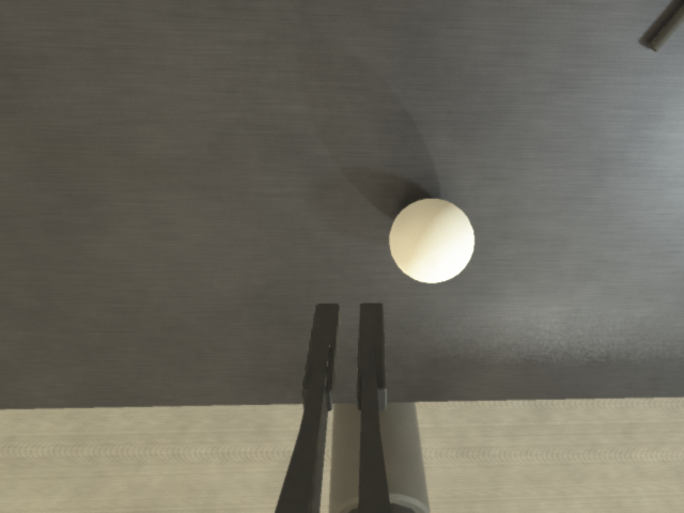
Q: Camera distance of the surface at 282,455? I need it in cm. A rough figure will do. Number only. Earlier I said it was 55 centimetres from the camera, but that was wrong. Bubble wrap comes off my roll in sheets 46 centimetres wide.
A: 69
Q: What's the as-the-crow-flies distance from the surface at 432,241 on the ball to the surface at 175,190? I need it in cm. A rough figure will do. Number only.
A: 13
